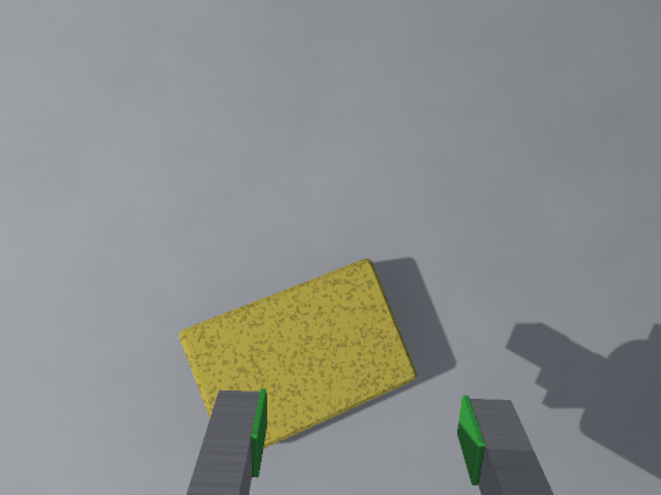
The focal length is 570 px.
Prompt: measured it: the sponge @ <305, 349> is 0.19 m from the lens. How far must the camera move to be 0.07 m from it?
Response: 0.12 m

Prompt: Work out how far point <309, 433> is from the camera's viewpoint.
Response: 0.21 m

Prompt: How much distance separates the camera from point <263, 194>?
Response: 0.22 m

